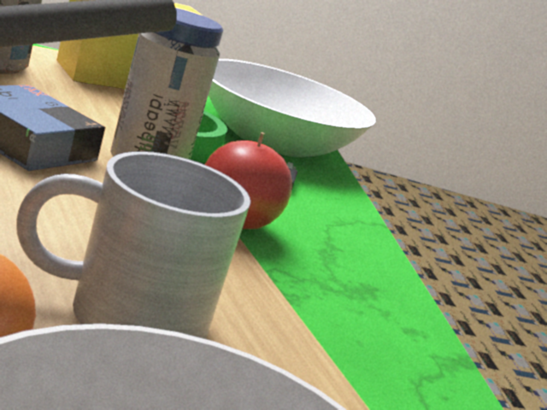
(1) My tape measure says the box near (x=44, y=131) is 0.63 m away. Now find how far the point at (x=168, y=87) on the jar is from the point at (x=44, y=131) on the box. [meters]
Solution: 0.103
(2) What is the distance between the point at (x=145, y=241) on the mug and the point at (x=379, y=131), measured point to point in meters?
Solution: 4.061
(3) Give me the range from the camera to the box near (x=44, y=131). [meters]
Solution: 0.63
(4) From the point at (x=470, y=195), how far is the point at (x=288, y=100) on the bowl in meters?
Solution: 3.769
